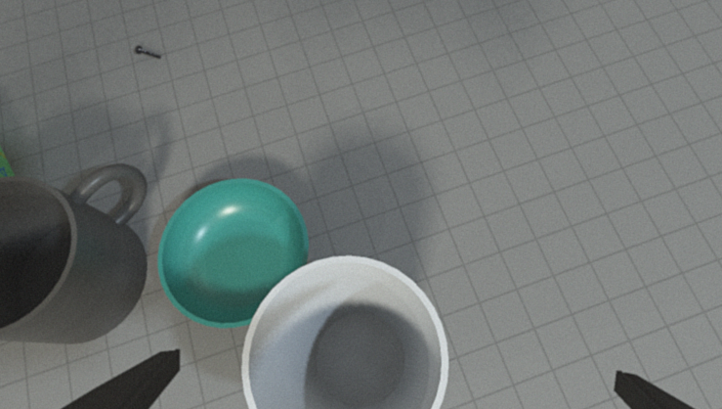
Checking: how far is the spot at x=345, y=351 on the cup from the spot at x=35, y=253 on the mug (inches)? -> 9.2 in
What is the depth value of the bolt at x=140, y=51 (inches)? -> 15.7 in
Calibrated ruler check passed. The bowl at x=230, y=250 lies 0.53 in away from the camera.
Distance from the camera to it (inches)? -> About 13.5 in, going by the photo. Is 0.53 in a typo?
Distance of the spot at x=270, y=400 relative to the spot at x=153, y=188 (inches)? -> 8.2 in
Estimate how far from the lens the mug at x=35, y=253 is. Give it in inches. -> 13.8 in
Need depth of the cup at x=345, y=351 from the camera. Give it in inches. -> 12.4 in
